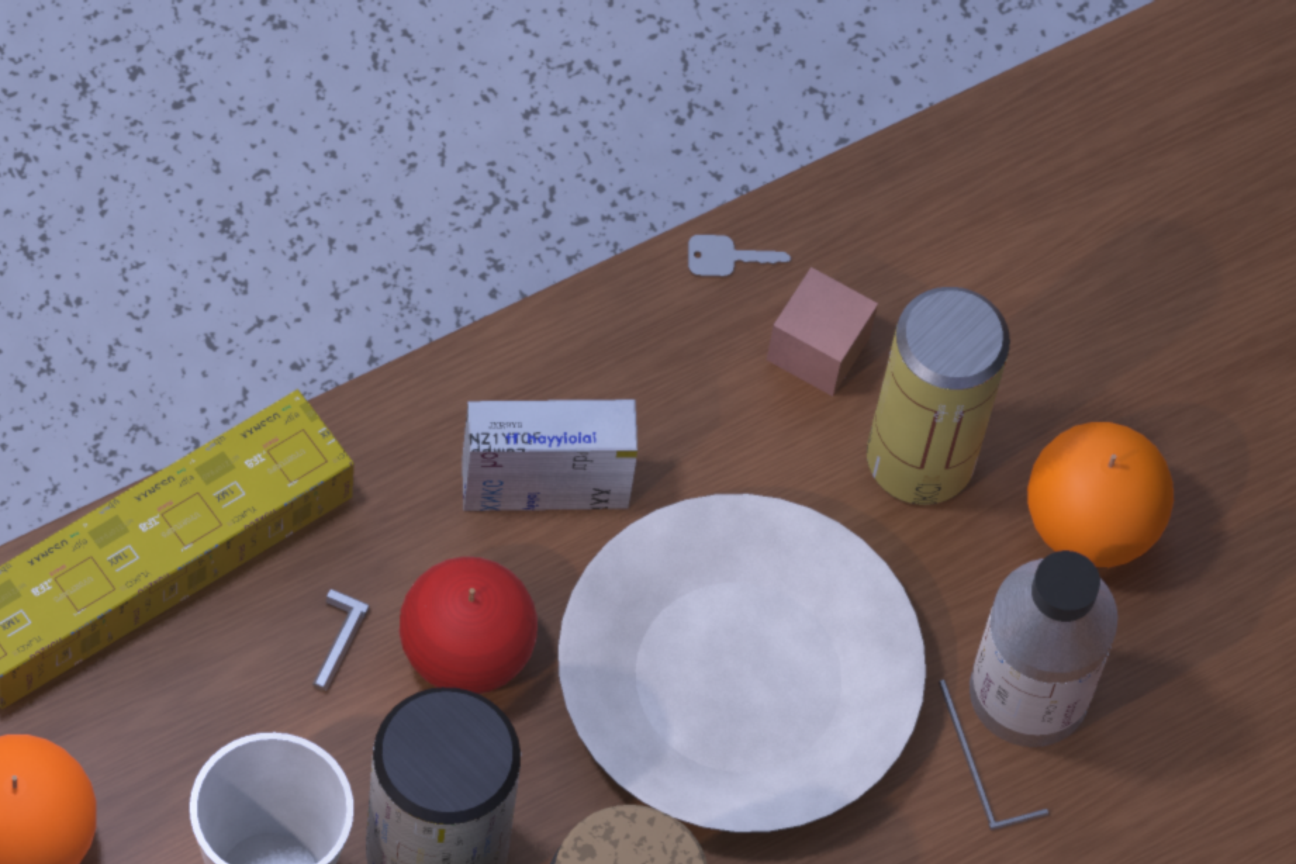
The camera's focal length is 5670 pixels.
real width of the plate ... 17 cm
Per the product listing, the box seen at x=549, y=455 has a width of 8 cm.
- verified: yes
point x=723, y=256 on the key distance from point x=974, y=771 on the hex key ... 29 cm
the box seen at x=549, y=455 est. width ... 8 cm
